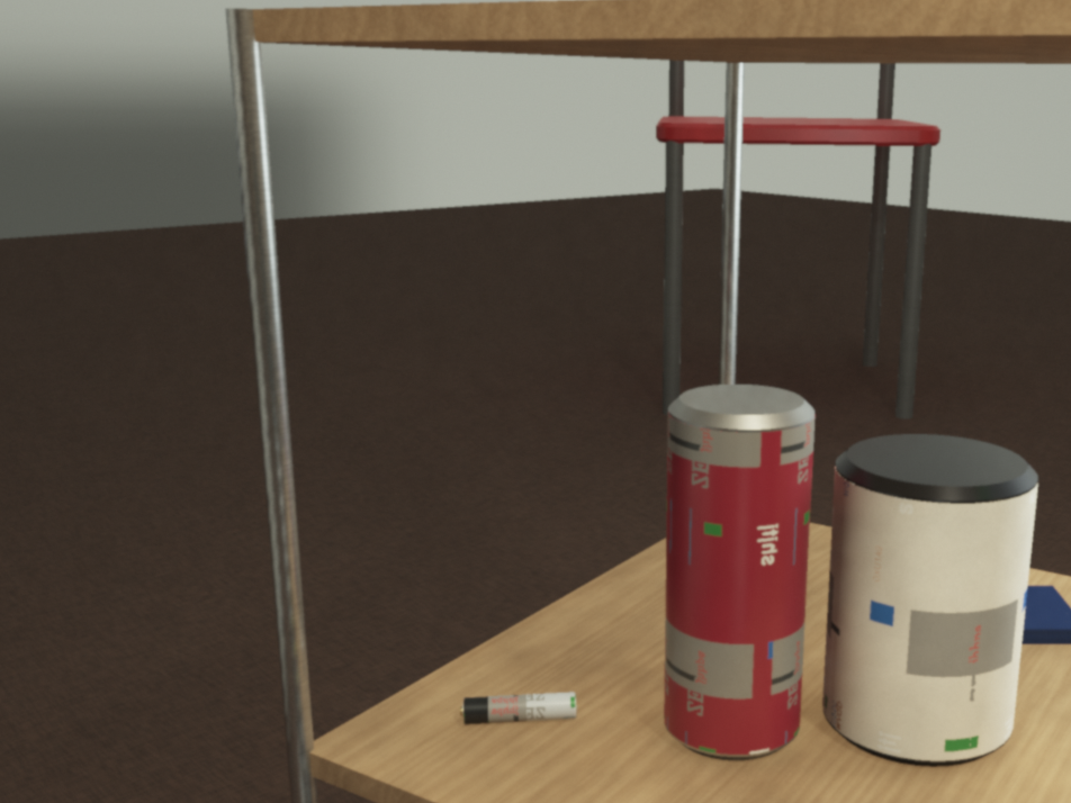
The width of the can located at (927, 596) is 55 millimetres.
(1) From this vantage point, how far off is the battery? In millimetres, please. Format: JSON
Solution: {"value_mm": 369}
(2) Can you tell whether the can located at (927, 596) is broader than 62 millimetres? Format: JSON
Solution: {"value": false}
